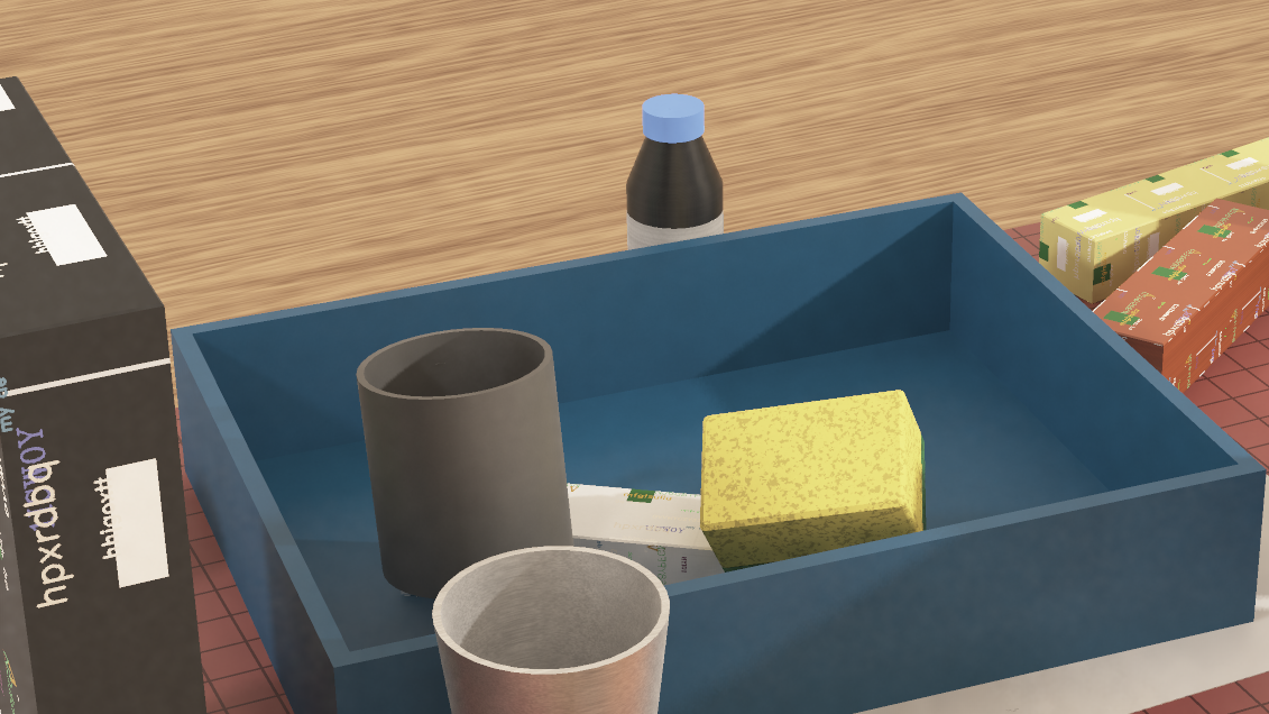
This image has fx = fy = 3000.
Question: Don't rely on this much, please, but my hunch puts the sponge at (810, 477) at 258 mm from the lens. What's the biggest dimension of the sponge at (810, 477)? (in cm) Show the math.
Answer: Distance: about 124.7 cm
Endpoints: (702, 495), (924, 465)
Apparent size = sqrt((924 - 702)^2 + (495 - 465)^2) = 224 px
Actual size = distance * apparent size / focal length = 124.7 * 224 / 3000 = 9.3 cm
